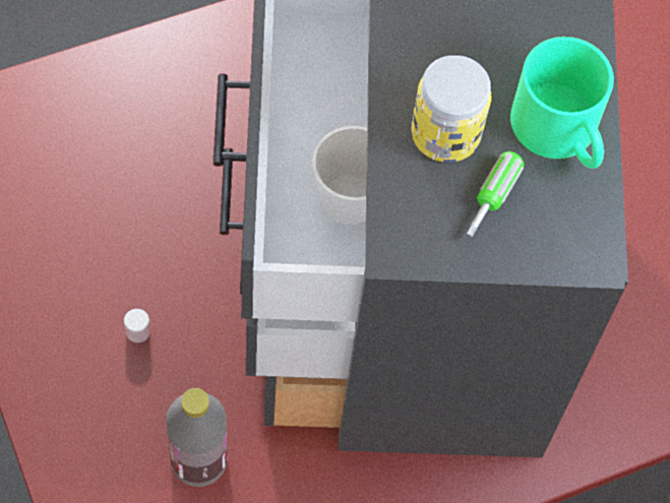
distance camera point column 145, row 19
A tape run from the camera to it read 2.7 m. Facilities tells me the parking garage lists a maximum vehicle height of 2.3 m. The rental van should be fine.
2.7 m
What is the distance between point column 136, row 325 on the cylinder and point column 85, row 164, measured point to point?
Approximately 0.21 m
